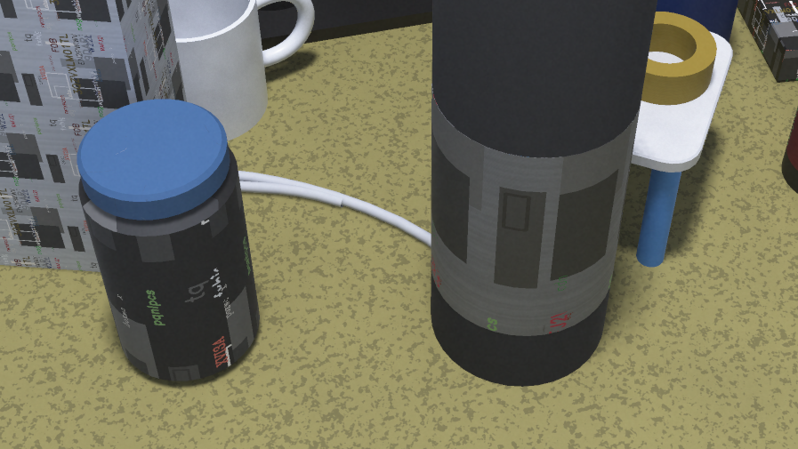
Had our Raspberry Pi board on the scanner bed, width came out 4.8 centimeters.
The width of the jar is 6.4 centimeters.
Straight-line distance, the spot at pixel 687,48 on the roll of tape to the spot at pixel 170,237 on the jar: 28.1 centimeters.
